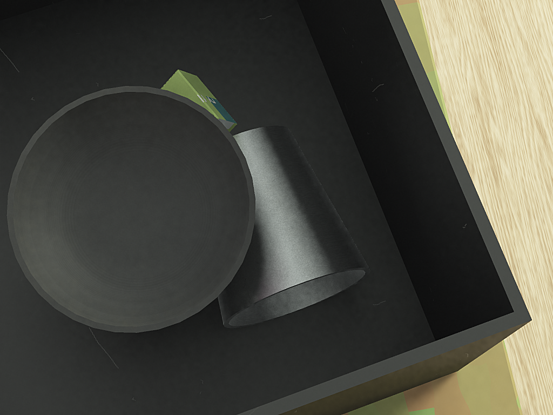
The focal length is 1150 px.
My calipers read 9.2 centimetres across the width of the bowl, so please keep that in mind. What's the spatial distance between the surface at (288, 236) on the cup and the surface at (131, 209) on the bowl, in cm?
I get 6.2 centimetres.
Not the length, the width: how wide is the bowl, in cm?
9.2 centimetres
